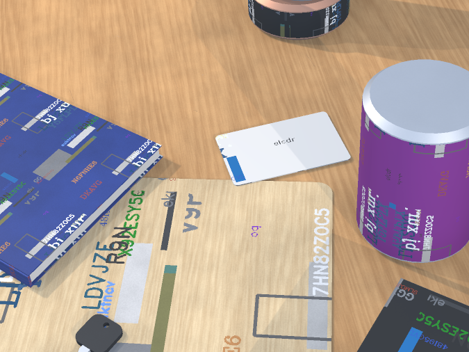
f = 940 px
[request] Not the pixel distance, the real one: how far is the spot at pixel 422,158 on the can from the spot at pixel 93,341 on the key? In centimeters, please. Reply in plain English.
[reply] I'd say 22.2cm.
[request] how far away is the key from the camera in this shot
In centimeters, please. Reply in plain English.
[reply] About 56.9cm.
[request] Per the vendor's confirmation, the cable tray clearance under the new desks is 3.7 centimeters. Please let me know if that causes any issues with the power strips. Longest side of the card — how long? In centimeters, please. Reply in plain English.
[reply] My estimate is 8.6cm.
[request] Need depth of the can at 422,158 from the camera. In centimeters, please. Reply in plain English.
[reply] Close to 52.9cm.
